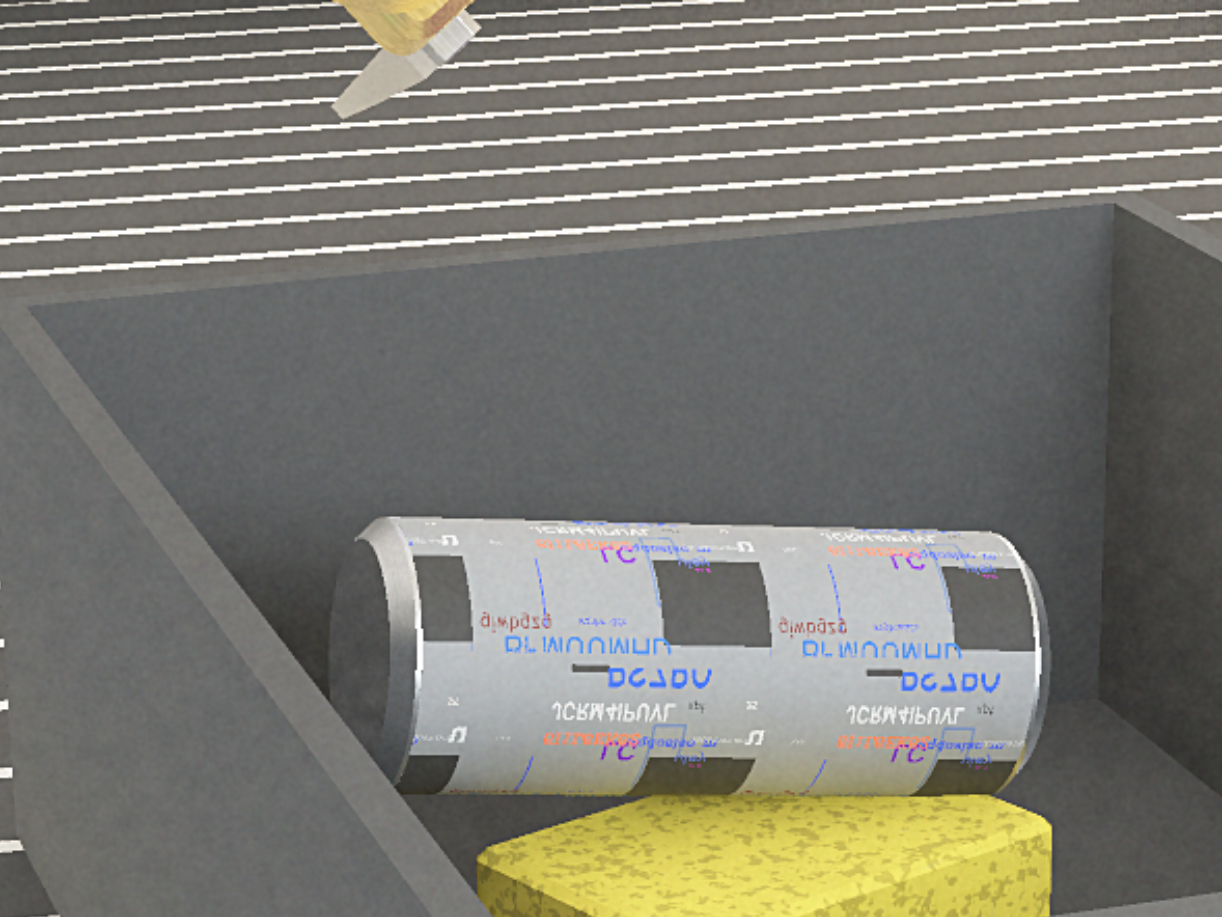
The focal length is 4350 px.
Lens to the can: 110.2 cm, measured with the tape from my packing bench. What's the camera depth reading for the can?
110.2 cm
